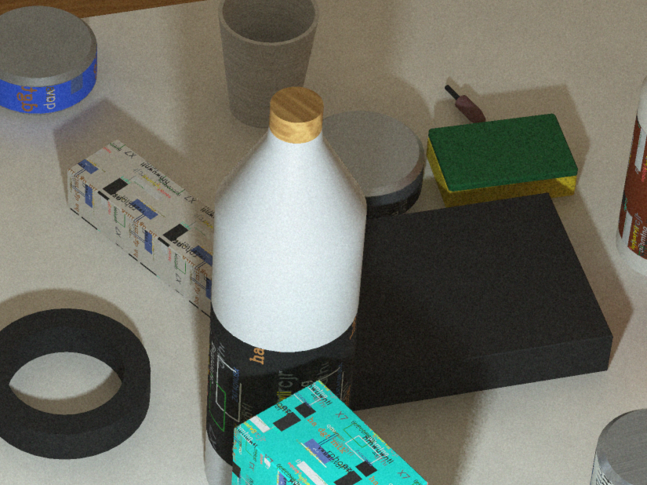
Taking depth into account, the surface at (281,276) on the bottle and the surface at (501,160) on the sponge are 39 cm apart.
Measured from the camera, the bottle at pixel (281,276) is 176 cm away.
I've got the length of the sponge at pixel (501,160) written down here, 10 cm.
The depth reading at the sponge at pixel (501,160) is 219 cm.
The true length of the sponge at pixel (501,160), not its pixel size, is 10 cm.
